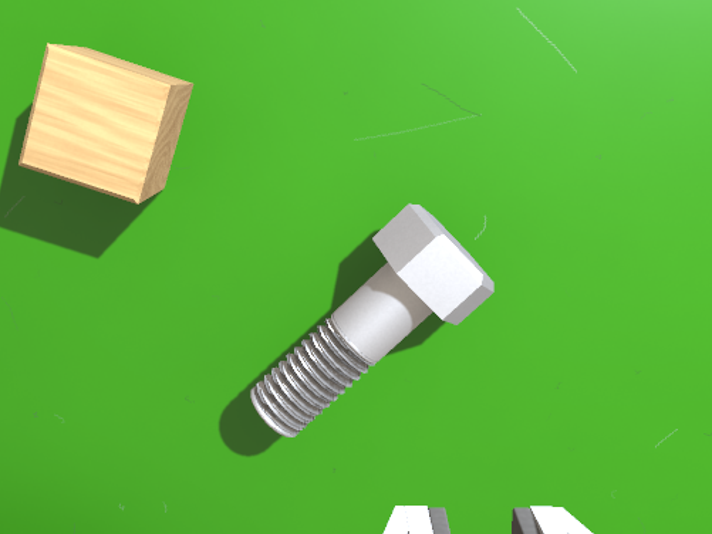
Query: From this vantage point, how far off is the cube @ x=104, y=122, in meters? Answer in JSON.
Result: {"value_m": 0.201}
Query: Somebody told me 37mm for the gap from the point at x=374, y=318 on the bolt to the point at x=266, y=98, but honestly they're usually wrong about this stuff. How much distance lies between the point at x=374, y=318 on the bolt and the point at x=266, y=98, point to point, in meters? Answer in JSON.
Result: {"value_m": 0.072}
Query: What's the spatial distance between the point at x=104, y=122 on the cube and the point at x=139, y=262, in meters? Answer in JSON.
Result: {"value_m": 0.055}
